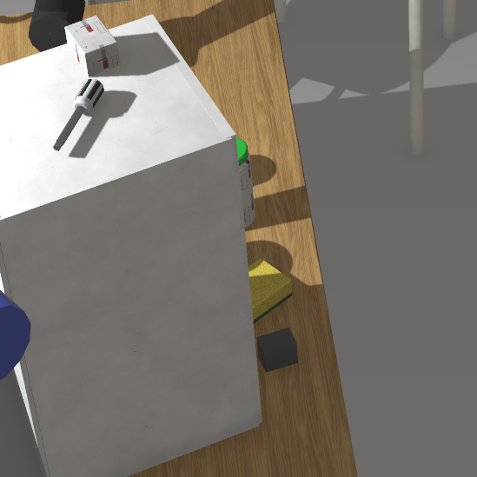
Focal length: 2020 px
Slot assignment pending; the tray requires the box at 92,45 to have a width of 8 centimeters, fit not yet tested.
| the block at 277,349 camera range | 278 centimeters |
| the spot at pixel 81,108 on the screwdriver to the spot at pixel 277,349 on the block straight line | 54 centimeters |
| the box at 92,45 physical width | 5 centimeters |
